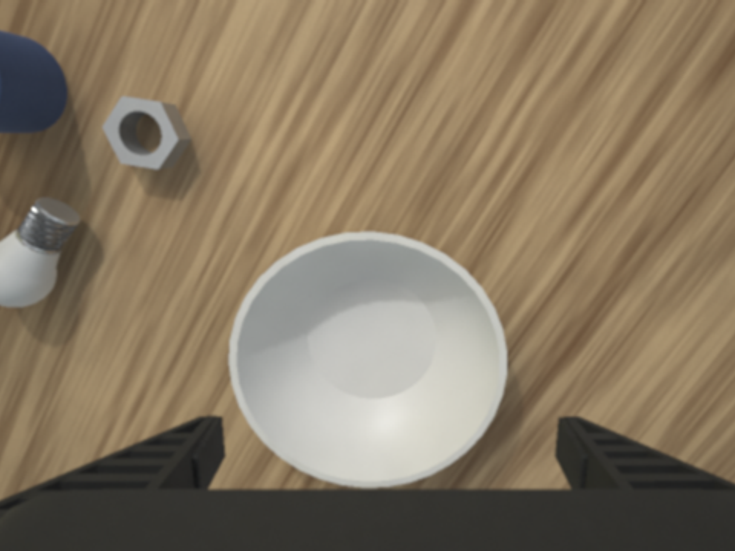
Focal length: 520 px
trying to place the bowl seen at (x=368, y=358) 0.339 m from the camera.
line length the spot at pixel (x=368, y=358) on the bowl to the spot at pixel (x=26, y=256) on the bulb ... 0.145 m
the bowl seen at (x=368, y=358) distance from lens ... 0.239 m
